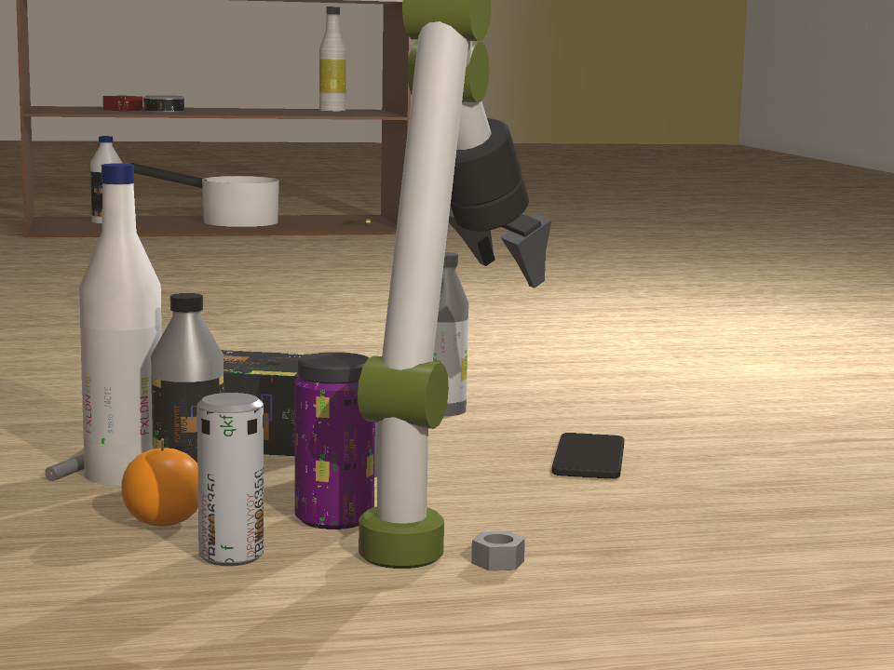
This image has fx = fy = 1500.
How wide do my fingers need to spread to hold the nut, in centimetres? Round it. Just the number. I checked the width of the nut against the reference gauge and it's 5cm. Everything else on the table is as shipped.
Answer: 5
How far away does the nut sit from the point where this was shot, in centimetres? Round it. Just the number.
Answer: 145
